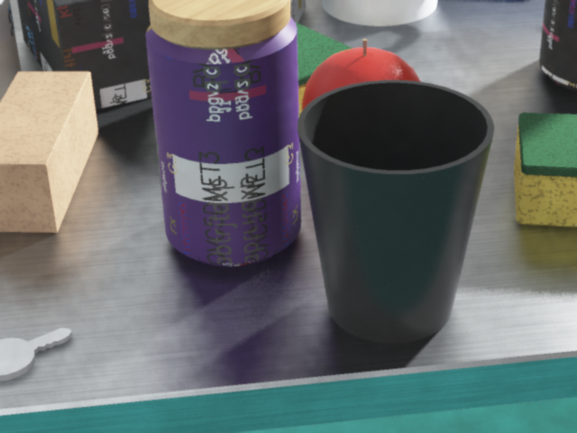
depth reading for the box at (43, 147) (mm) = 641
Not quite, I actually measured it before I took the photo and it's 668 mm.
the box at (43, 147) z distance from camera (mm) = 668
